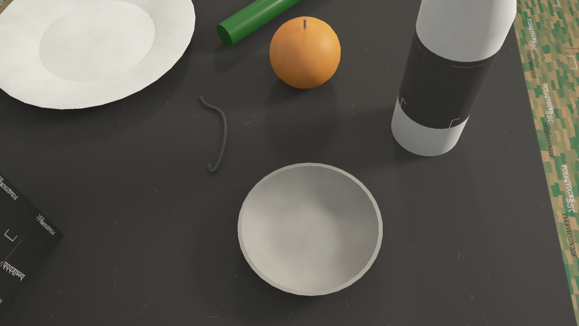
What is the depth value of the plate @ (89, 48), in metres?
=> About 0.5 m.
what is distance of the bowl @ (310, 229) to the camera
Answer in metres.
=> Maybe 0.38 m.
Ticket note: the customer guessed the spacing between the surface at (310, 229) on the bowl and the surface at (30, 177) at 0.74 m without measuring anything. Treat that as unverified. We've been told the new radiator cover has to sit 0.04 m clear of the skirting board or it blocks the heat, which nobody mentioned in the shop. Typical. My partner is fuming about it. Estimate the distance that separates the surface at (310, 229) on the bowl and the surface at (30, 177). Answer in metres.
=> approx 0.25 m
